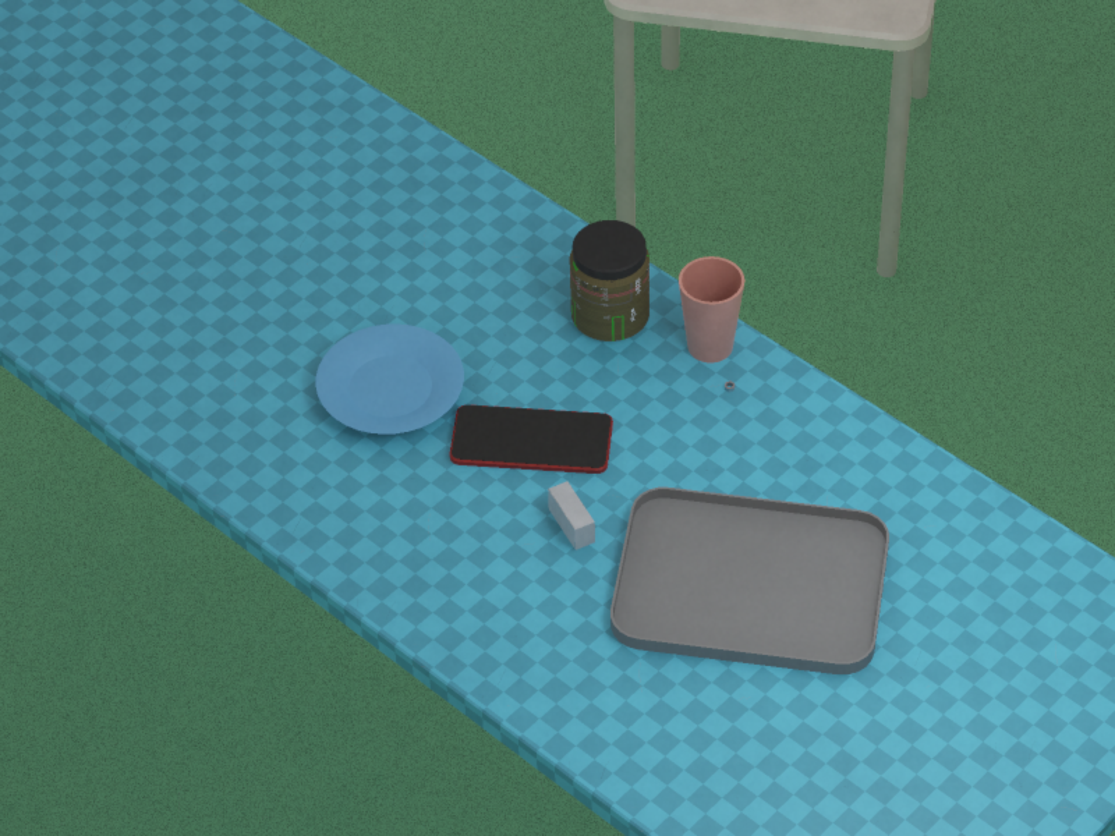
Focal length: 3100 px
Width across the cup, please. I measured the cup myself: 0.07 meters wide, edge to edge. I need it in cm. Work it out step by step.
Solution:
Physical span = 7.0 cm (as stated)
No estimate is needed, so the answer is 7.0 cm.
